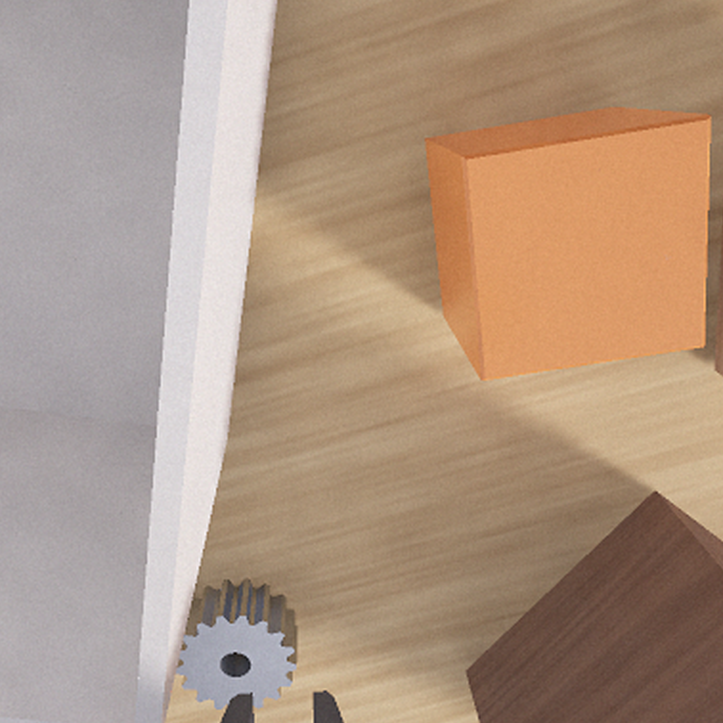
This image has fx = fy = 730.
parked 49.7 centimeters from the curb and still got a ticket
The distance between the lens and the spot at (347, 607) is 15.5 centimeters.
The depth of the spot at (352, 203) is 12.4 centimeters.
